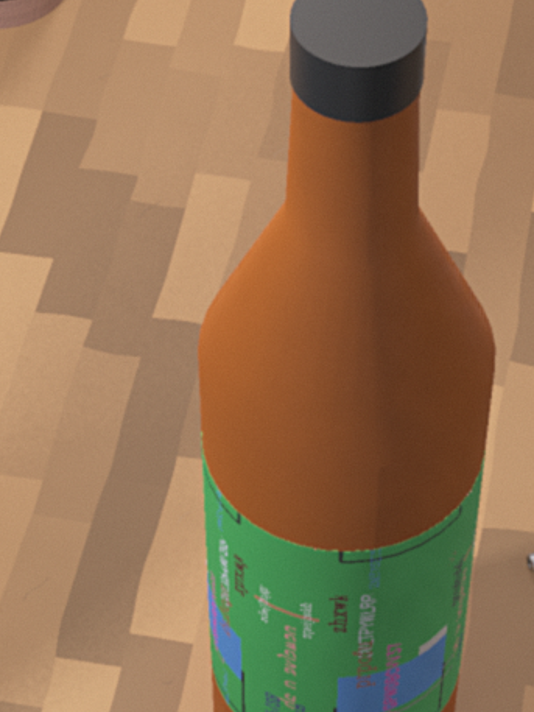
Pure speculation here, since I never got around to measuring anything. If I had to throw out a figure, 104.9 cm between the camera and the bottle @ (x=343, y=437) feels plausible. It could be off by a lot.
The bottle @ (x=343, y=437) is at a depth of 56.1 cm.
